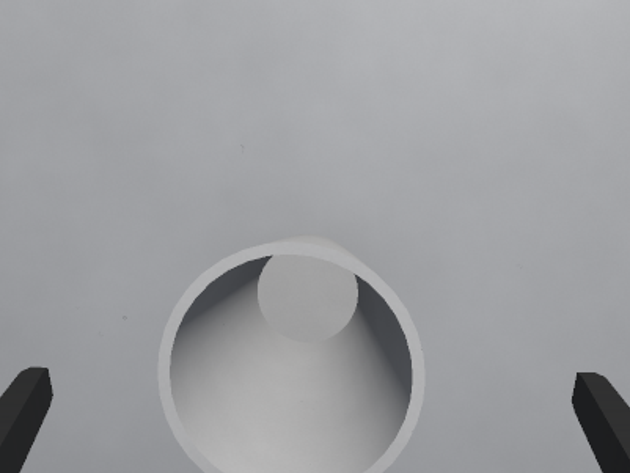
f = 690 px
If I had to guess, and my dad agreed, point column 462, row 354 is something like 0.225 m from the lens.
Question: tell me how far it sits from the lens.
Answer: 0.28 m

